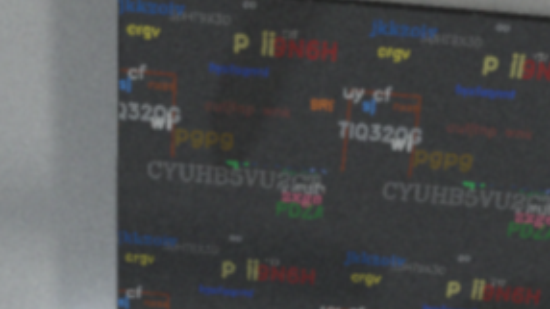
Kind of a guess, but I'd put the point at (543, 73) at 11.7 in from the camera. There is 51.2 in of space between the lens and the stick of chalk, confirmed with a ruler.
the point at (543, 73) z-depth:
6.6 in
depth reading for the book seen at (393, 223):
7.2 in
